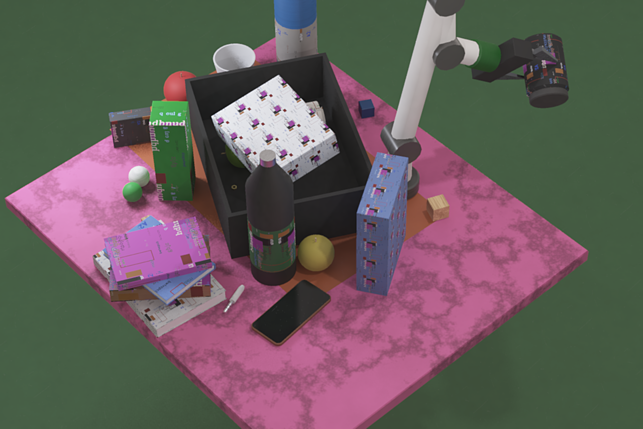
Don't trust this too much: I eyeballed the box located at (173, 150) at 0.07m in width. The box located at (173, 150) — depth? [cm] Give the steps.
Physical size ~ 7.7 cm
Opposite edges: (152, 152), (192, 148)
Size in pixels = sqrt((192 - 152)**2 + (152 - 148)**2) = 40 px
Focal length ~ 1620 px
Distance from the camera = focal length * physical size / size in pixels = 1620 * 7.7 / 40 = 311.9 cm
